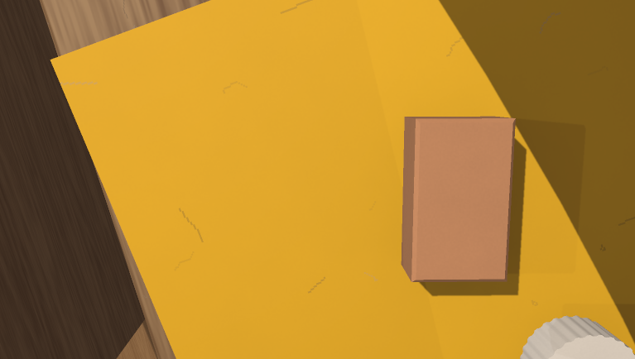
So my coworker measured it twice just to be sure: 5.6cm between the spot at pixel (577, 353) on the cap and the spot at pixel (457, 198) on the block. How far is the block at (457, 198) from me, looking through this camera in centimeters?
13.4cm.

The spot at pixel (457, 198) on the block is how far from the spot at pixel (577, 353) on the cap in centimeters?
5.6cm.

